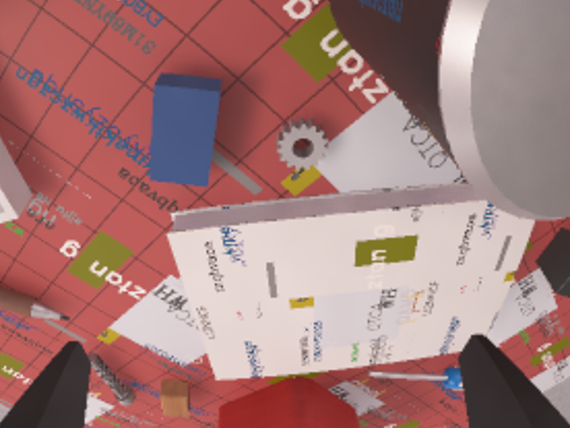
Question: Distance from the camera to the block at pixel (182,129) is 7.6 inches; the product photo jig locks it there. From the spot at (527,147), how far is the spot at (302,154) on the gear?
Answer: Around 5.8 inches.

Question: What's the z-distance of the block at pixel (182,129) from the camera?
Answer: 7.6 inches.

